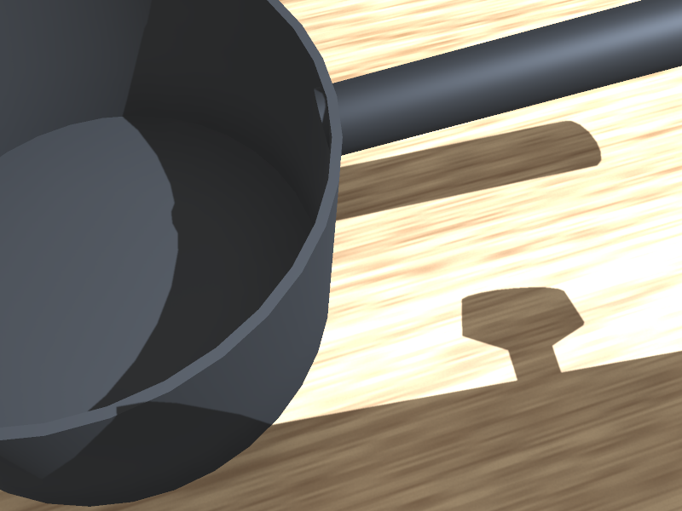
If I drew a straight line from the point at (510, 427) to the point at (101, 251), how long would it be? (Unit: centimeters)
16.8
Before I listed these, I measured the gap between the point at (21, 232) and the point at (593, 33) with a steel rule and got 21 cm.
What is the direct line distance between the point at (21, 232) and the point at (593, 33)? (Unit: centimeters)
21
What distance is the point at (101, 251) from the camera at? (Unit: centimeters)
28.7
